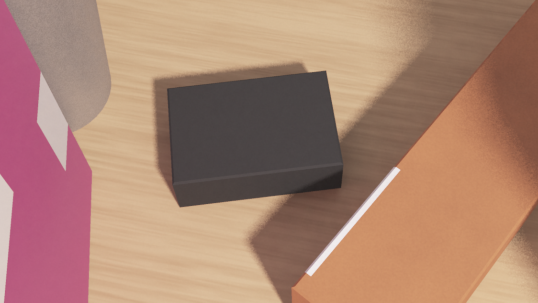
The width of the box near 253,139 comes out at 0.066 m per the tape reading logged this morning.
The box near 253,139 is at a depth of 0.304 m.
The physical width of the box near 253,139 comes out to 0.066 m.
